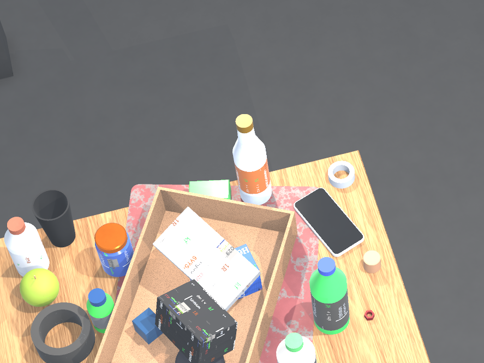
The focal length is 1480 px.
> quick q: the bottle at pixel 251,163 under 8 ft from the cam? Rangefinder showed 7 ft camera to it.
Yes
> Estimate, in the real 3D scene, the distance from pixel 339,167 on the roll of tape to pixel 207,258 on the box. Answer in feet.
1 ft
